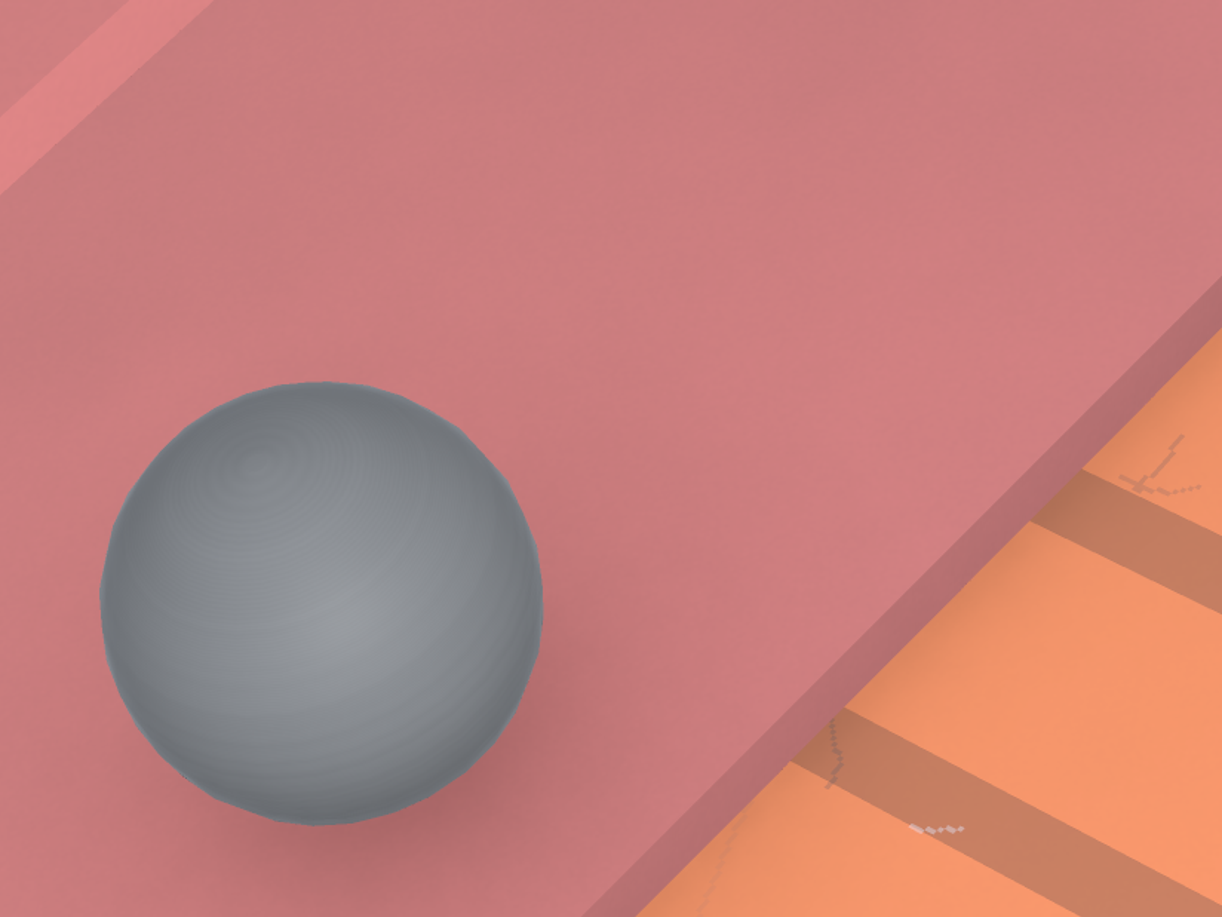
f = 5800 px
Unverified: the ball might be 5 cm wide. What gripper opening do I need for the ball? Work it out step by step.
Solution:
Distance from the camera ~ 56.5 cm
Edges: (159, 754), (482, 452)
Apparent span = sqrt((482 - 159)**2 + (754 - 452)**2) = 442 px
True span = distance from the camera * apparent span / focal length = 56.5 * 442 / 5800 = 4.3 cm
